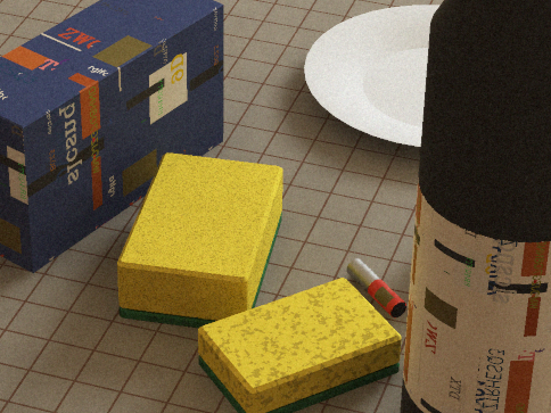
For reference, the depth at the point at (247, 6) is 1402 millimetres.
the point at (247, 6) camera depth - 1402 millimetres
